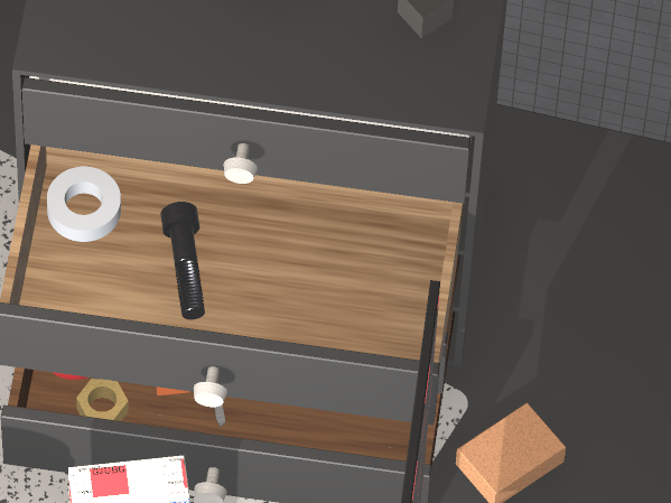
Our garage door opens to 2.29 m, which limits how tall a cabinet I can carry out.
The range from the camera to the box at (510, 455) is 4.57 m.
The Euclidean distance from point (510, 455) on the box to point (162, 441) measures 0.3 m.
